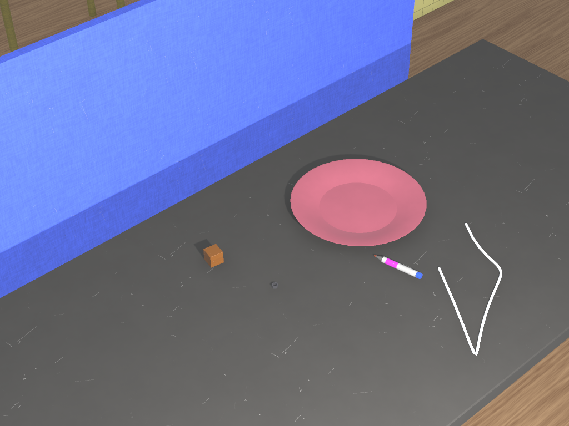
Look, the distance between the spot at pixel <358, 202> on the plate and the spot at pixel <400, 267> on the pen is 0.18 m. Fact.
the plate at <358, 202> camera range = 1.75 m.
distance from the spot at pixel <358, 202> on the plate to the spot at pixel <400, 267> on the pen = 0.18 m.
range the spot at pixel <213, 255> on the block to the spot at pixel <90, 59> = 0.43 m.
